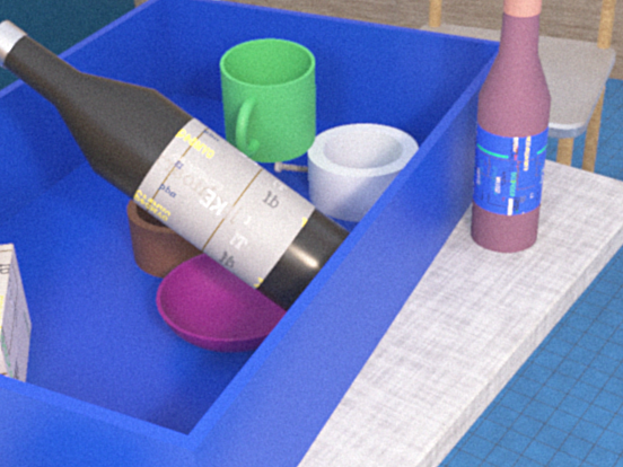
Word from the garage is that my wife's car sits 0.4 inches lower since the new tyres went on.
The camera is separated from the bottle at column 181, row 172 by 29.1 inches.
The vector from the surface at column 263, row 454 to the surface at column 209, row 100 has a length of 24.4 inches.
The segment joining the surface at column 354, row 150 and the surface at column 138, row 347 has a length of 12.7 inches.
